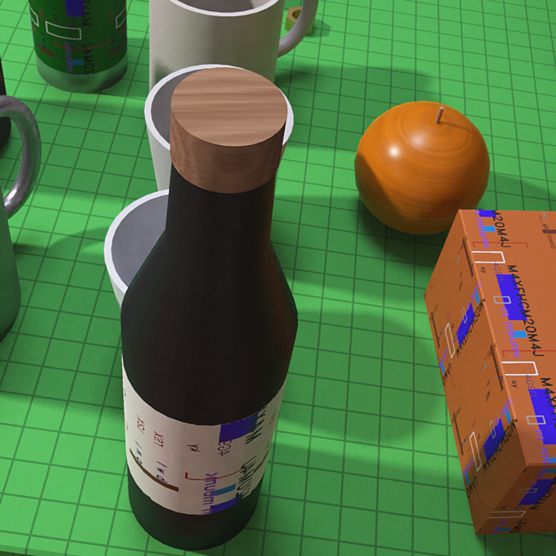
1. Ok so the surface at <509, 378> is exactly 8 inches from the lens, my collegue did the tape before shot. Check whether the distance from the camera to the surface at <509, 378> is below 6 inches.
no
